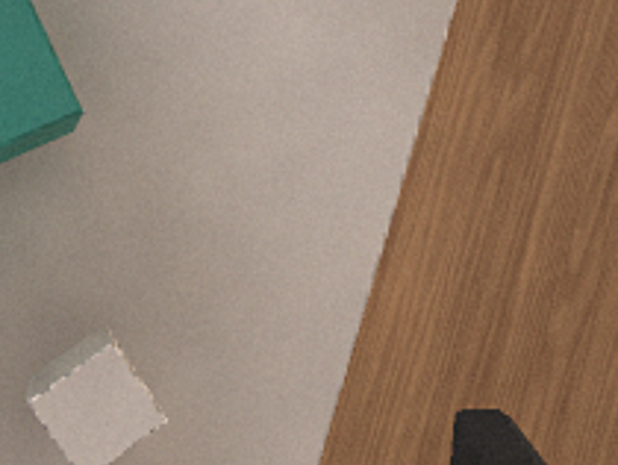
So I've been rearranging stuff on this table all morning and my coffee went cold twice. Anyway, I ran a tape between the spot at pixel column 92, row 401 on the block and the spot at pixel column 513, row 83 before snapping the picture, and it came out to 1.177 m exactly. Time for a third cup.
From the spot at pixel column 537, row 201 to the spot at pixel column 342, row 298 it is 1.124 m.
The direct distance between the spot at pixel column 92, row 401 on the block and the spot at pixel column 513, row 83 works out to 1.177 m.
